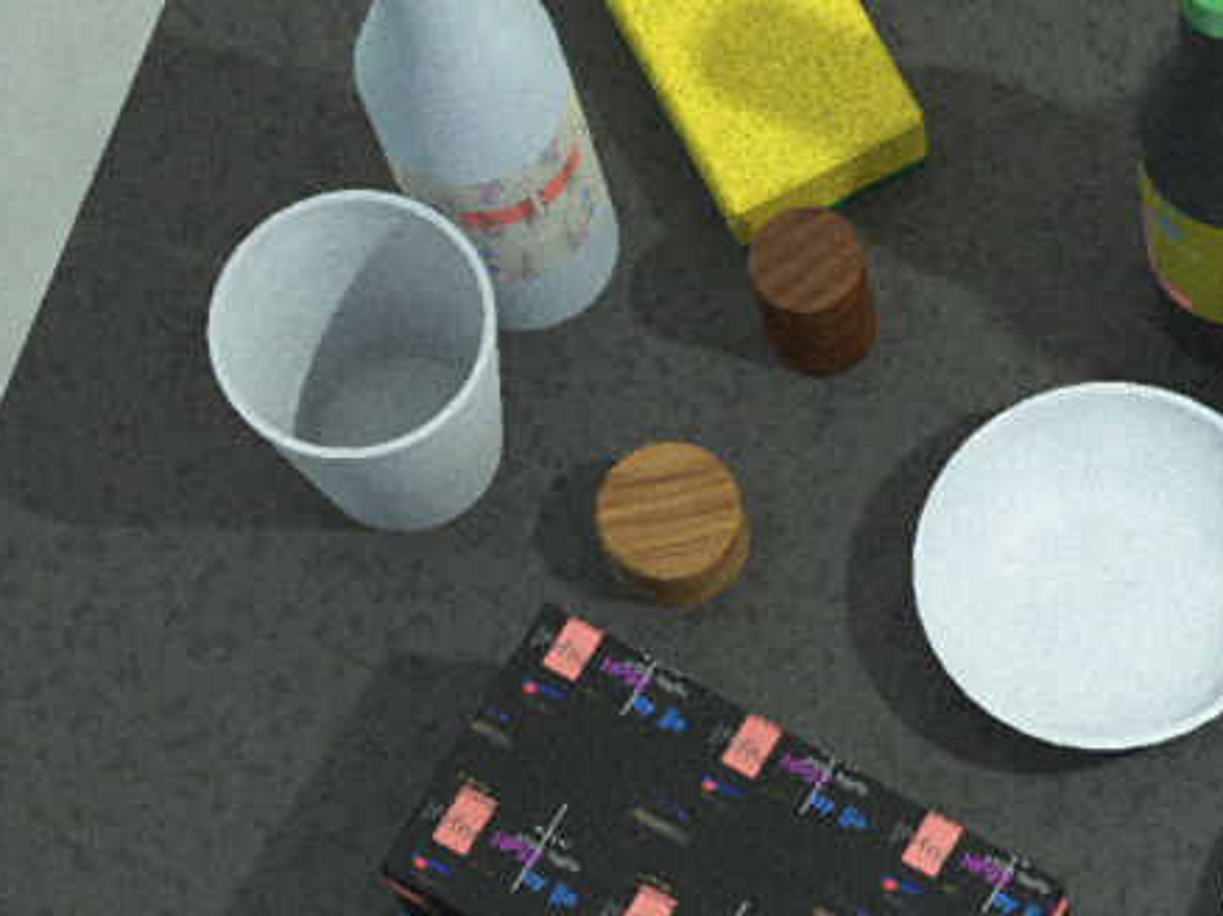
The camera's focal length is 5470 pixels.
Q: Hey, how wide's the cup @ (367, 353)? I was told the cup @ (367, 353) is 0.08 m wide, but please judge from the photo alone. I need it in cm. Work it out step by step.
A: Depth ≈ 166.1 cm
Opposite edges: (256, 229), (495, 468)
Size in the image = sqrt((495 - 256)^2 + (468 - 229)^2) = 338 px
Real size = depth * size in the image / focal length = 166.1 * 338 / 5470 = 10.3 cm
